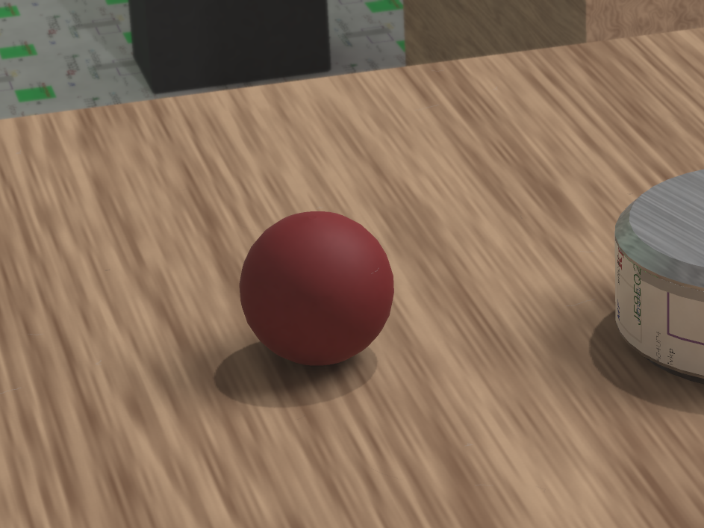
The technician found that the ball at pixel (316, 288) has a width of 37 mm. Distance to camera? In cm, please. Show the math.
Actual size ≈ 3.7 cm (from the question)
Edge pixels: (258, 238), (375, 338)
Apparent size = √((375 − 258)² + (338 − 238)²) = 154 px
Focal length ≈ 2680 px
Depth = focal length × actual size / apparent size = 2680 × 3.7 / 154 = 64.4 cm
